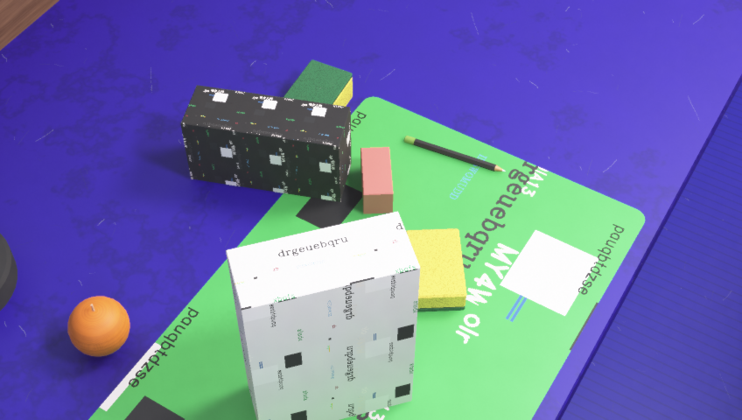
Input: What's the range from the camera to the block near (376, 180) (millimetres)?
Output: It's 1227mm away.
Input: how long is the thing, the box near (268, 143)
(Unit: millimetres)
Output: It's about 191mm long.
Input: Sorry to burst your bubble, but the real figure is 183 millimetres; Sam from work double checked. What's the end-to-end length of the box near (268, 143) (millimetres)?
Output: 183mm.
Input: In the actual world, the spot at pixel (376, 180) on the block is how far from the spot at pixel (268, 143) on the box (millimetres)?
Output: Straight line: 124mm.
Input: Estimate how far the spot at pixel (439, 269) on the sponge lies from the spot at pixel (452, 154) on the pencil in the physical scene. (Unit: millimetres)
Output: I get 179mm.
